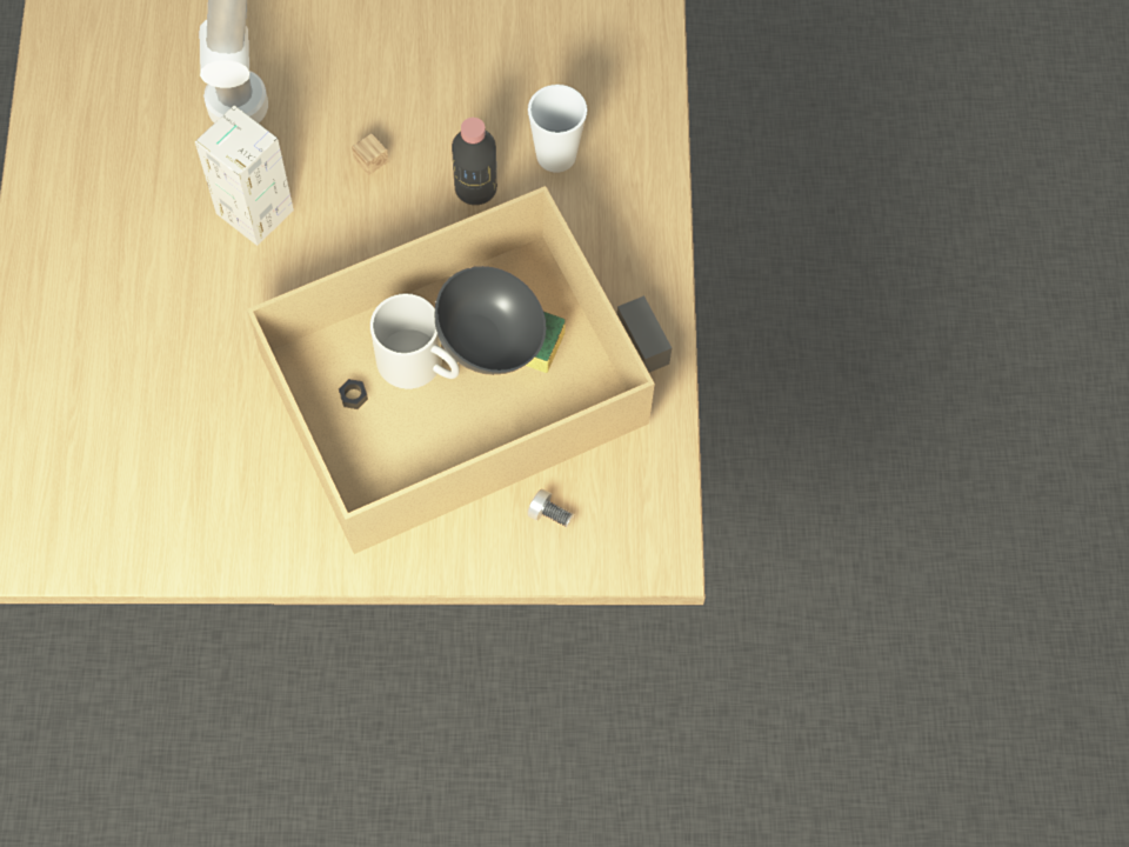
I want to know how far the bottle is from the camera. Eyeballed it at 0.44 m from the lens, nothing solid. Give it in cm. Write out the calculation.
True span ≈ 5.4 cm
Edge pixels: (453, 162), (495, 160)
Apparent span = sqrt((495 - 453)^2 + (162 - 160)^2) = 42 px
Focal length ≈ 1940 px
Depth = focal length * true span / apparent span = 1940 * 5.4 / 42 = 249.4 cm
